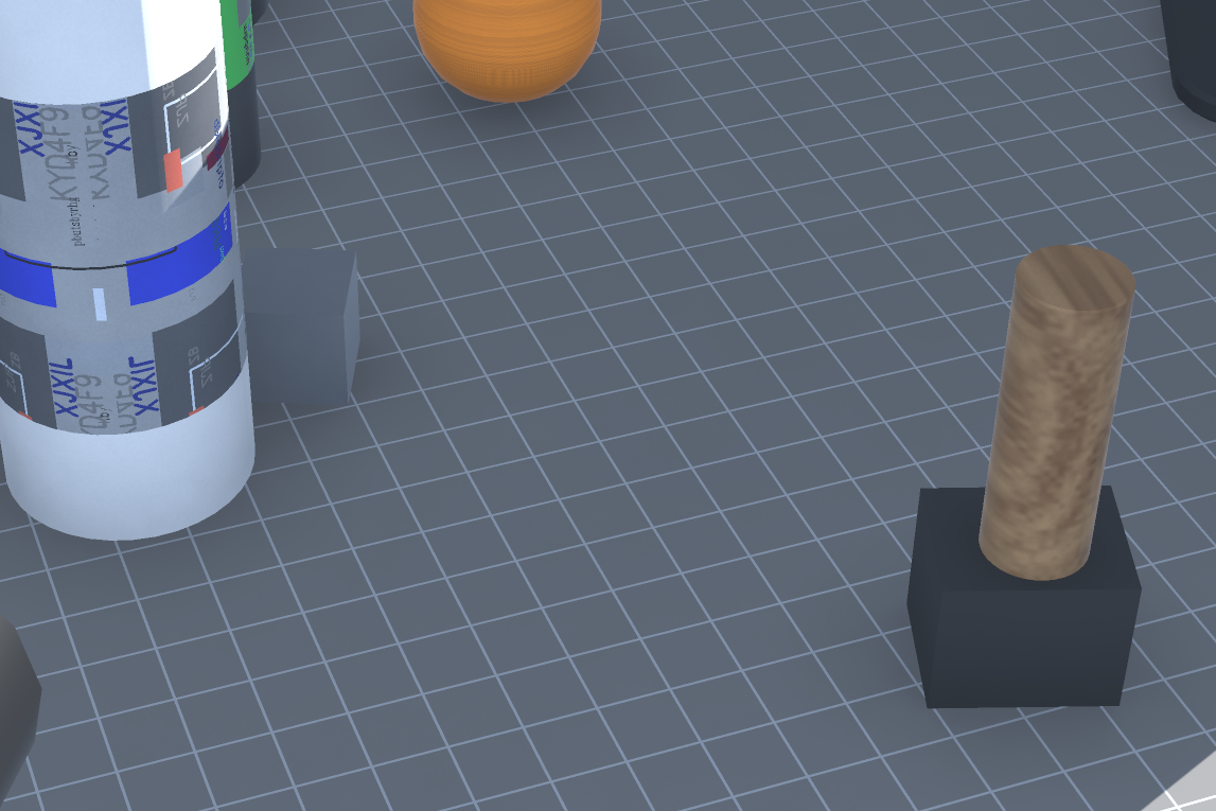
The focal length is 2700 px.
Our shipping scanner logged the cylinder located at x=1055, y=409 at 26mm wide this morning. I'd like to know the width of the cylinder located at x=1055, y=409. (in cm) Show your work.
Real span ~ 2.6 cm (as stated)
There's nothing to calculate: the width is 2.6 cm.
